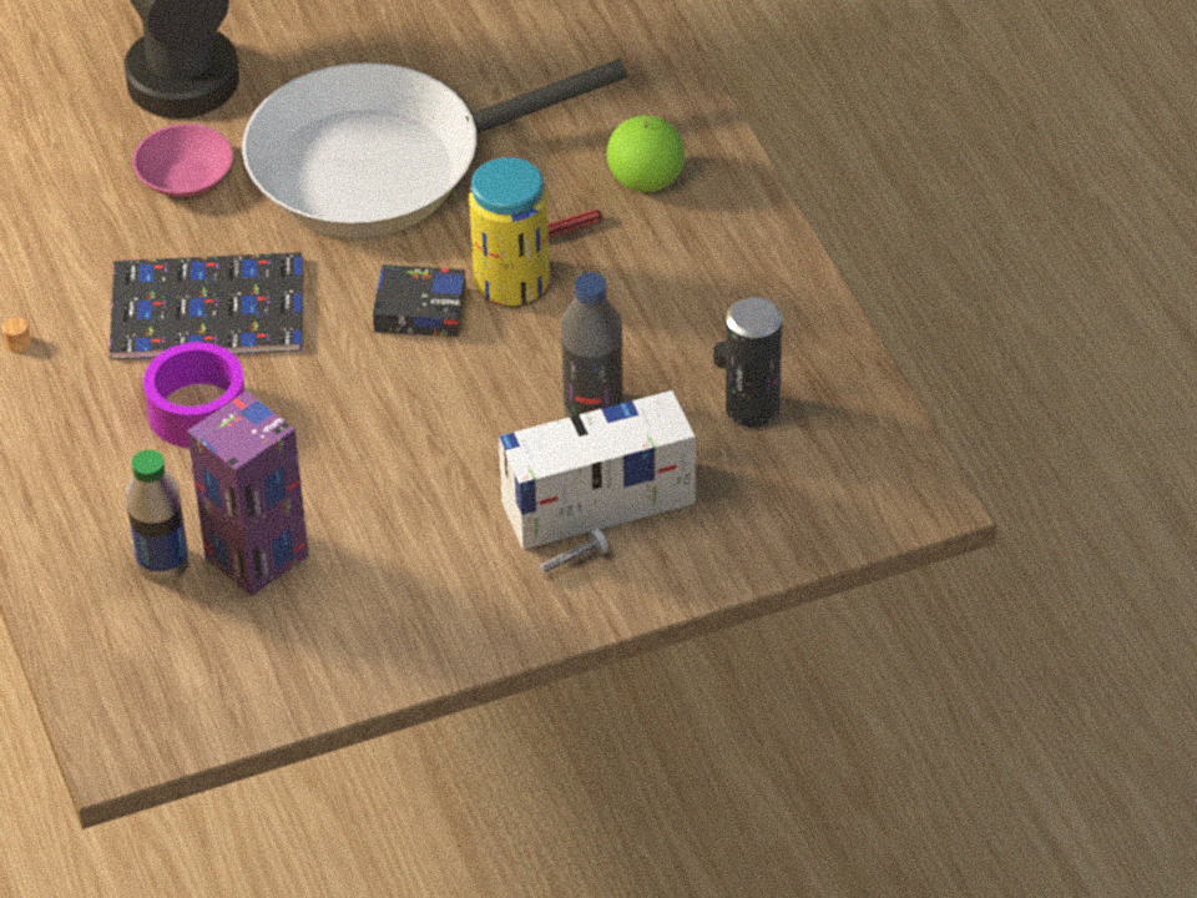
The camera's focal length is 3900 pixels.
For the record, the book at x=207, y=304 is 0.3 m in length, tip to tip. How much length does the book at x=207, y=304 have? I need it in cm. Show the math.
Real span = 30.0 cm (given)
So the length is 30.0 cm.
